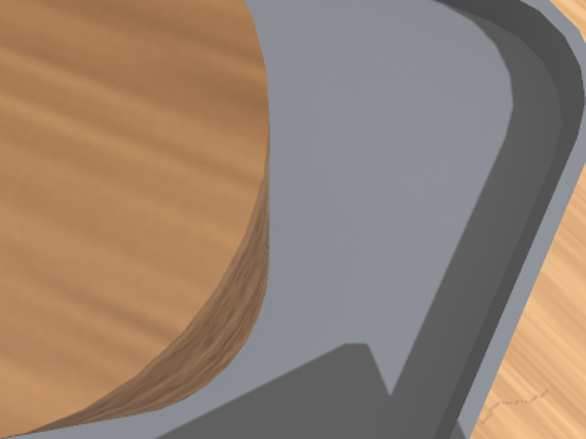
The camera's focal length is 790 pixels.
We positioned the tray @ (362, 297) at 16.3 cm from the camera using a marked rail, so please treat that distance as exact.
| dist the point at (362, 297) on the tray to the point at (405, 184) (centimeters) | 2.5 |
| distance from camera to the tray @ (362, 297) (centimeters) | 16.3 |
